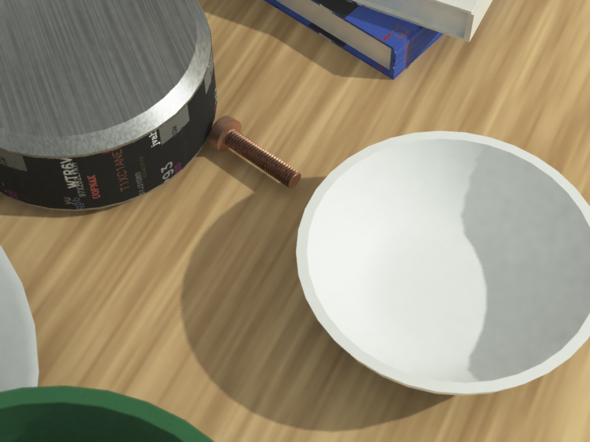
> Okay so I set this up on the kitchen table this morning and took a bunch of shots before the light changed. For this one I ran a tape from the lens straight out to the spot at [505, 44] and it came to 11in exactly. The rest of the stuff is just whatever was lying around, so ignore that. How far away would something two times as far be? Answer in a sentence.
That would be 22in.
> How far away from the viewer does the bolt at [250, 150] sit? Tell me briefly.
9.9in.
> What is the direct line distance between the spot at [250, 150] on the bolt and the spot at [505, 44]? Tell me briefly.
Straight line: 3in.
